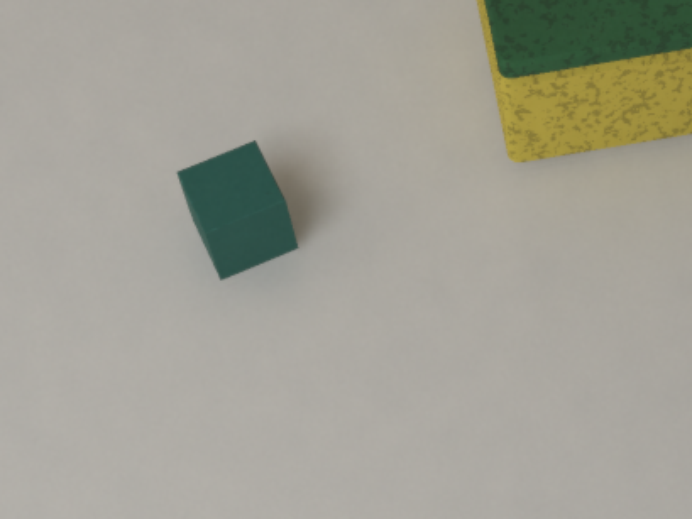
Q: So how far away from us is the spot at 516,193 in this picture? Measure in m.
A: Approximately 0.495 m.
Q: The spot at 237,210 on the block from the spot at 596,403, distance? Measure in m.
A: Approximately 0.098 m.
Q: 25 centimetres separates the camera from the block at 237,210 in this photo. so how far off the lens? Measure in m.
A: 0.25 m.
